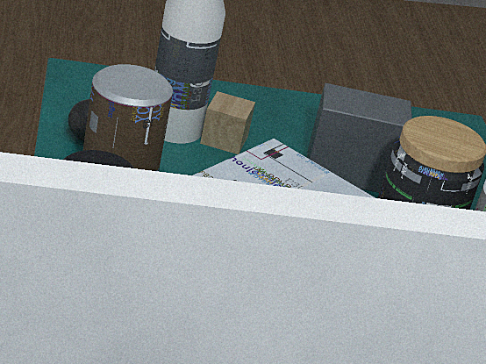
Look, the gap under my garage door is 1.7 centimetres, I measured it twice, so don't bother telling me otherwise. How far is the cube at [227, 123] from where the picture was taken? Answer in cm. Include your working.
Real span ≈ 4.6 cm
Endpoints: (205, 116), (248, 128)
Span in the image = √((248 - 205)² + (128 - 116)²) = 45 px
Focal length ≈ 1190 px
Distance from the camera = focal length · real span / span in the image = 1190 · 4.6 / 45 = 121.6 cm
